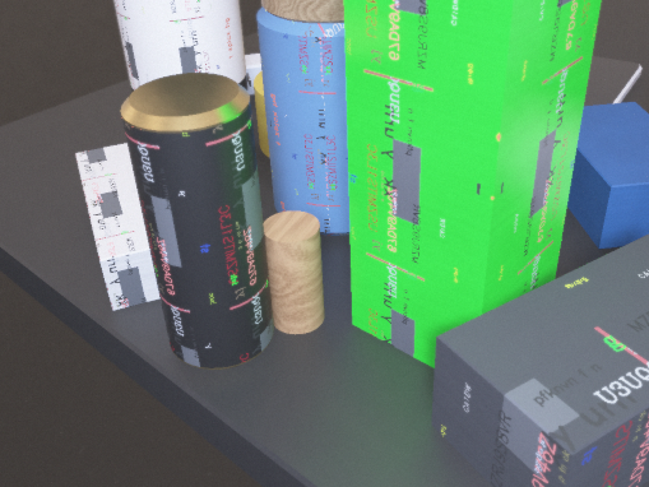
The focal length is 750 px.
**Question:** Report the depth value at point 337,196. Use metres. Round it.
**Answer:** 0.43 metres.

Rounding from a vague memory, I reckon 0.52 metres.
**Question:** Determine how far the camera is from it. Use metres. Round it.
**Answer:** 0.43 metres.

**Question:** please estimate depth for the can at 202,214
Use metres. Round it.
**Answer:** 0.31 metres.

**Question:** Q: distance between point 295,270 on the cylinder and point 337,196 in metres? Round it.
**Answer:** 0.09 metres.

